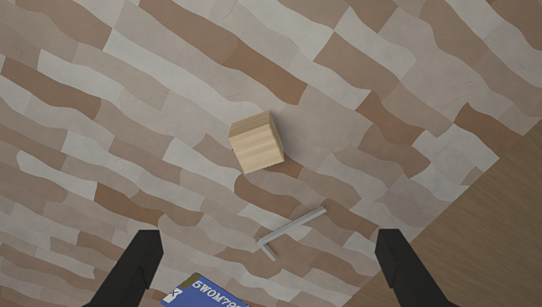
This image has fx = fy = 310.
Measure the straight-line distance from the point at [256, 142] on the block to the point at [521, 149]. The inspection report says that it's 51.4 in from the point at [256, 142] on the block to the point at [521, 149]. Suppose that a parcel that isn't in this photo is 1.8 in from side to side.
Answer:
51.4 in.
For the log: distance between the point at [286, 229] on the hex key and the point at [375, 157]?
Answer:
~3.4 in.
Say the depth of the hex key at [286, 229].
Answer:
~9.4 in.
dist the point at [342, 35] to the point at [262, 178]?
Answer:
~4.3 in.
